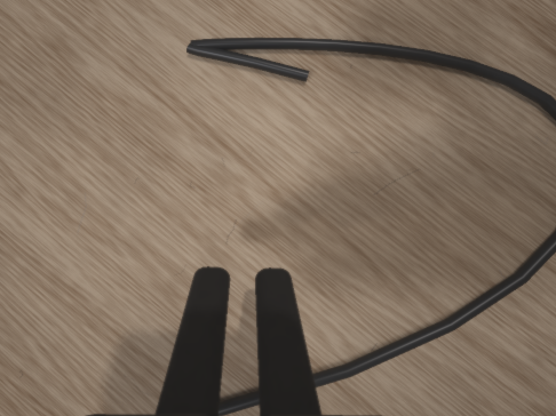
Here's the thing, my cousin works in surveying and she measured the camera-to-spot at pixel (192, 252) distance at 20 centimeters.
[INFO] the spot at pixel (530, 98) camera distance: 20.8 centimeters
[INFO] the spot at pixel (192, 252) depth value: 20 centimeters
